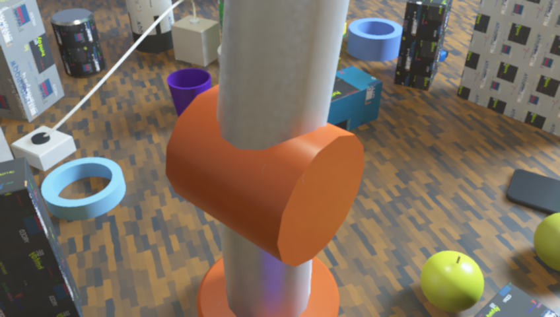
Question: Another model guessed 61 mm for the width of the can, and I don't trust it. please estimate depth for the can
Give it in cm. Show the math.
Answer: True size ~ 7.2 cm
Endpoints: (58, 48), (98, 38)
Size in the image = sqrt((98 - 58)**2 + (48 - 38)**2) = 41 px
Focal length ~ 490 px
Distance from the camera = focal length * true size / size in the image = 490 * 7.2 / 41 = 86.0 cm
